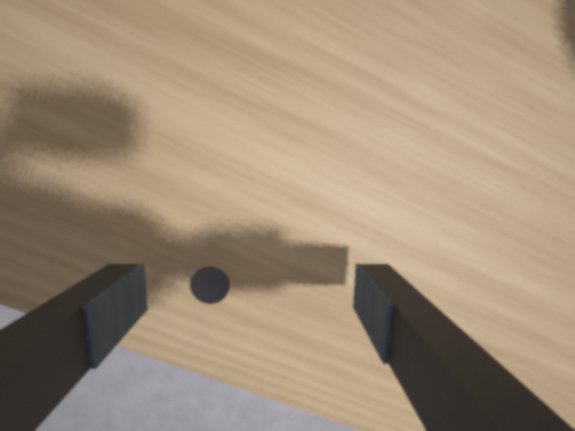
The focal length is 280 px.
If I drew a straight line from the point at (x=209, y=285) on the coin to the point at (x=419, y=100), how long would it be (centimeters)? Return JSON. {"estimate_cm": 14}
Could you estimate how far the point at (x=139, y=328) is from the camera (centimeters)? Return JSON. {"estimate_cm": 15.2}
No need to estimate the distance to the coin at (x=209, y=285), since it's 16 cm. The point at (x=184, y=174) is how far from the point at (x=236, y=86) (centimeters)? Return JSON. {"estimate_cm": 5.3}
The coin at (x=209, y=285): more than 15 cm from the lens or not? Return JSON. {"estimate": true}
